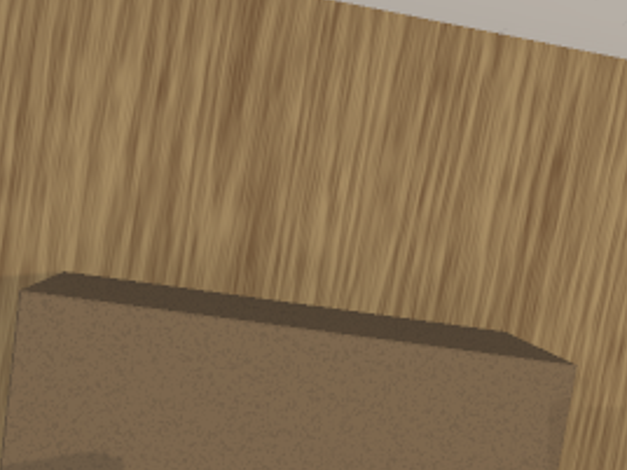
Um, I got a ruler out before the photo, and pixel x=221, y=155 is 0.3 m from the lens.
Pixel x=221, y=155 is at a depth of 0.3 m.
